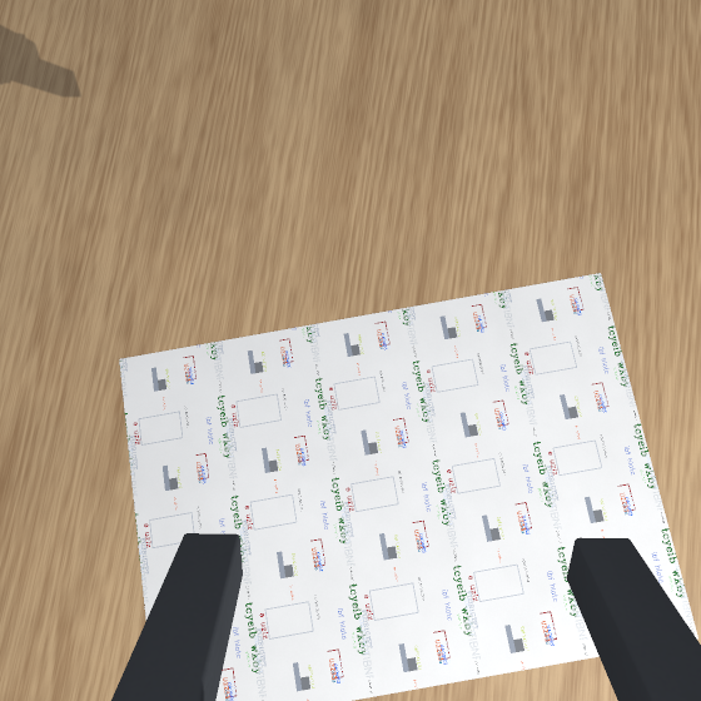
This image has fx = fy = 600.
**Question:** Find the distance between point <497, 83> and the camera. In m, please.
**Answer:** roughly 0.39 metres

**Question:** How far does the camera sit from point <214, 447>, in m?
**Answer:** roughly 0.36 metres

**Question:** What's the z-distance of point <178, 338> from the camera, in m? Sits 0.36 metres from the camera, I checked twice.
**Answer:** 0.36 metres

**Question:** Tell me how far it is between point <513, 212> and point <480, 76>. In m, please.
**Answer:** roughly 0.09 metres

